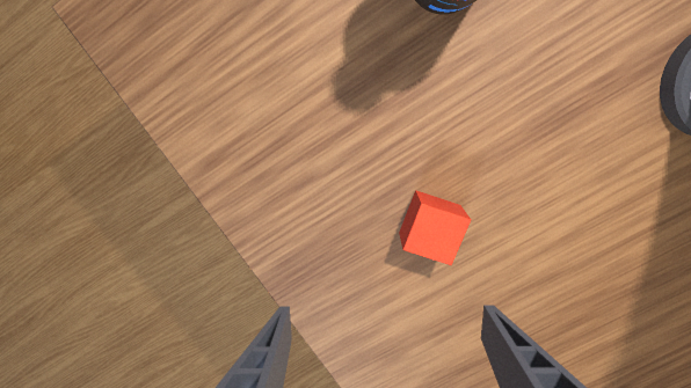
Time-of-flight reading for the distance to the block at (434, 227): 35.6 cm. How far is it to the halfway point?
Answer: That comes to 17.8 cm.
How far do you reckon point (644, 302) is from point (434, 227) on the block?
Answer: 22.6 cm
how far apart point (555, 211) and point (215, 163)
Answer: It comes to 30.6 cm.
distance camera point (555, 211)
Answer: 39.2 cm from the camera.
